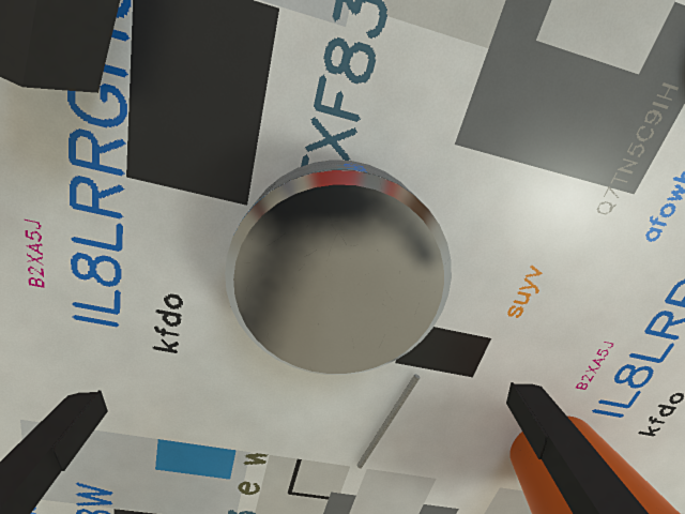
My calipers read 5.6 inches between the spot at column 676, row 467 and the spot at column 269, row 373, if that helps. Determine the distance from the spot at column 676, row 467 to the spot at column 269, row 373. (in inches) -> 5.6 inches
